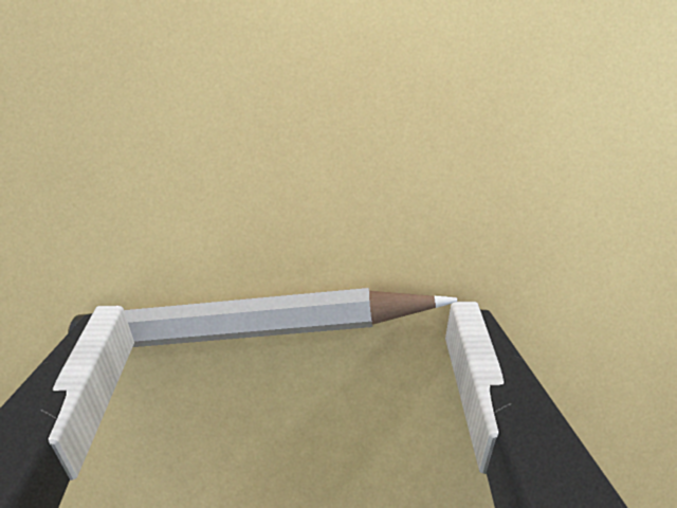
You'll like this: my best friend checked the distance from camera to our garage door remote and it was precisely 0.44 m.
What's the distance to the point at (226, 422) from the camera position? 0.129 m
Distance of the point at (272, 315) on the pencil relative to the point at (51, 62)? 0.081 m
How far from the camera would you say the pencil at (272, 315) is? 0.117 m
